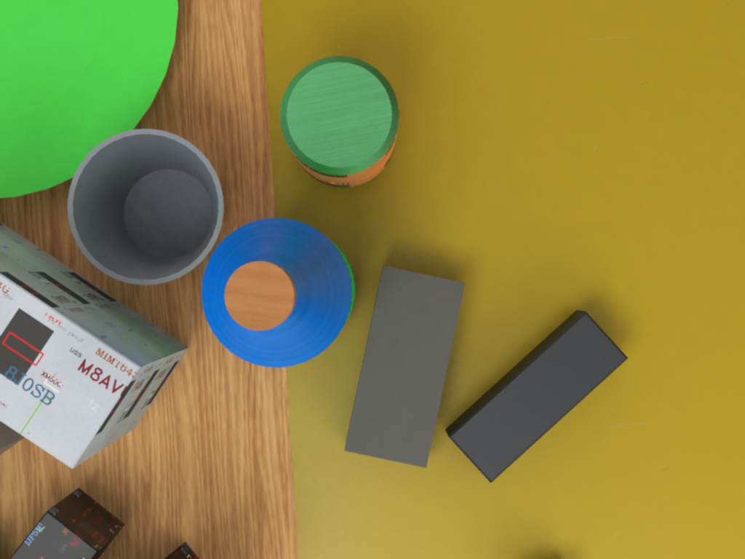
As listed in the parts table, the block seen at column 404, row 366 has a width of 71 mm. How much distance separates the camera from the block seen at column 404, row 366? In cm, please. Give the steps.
True size ≈ 7.1 cm (as stated)
Endpoints: (363, 358), (445, 375)
Apparent size = √((445 − 363)² + (375 − 358)²) = 84 px
Focal length ≈ 1490 px
Distance from the camera = focal length × true size ÷ apparent size = 1490 × 7.1 ÷ 84 = 125.9 cm
